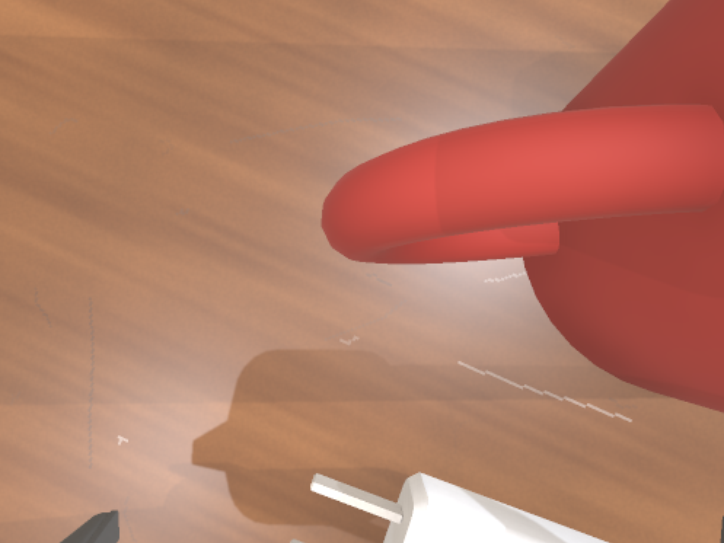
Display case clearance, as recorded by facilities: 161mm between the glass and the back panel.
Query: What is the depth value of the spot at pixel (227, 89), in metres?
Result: 0.133 m.
